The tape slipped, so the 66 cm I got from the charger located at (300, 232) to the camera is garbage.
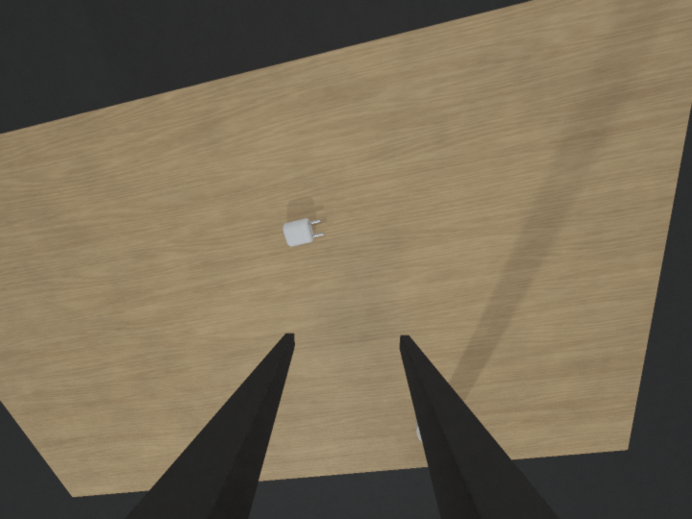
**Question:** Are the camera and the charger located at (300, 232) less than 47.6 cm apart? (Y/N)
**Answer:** Y.

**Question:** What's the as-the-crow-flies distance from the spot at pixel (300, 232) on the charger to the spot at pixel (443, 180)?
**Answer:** 20.8 cm or so.

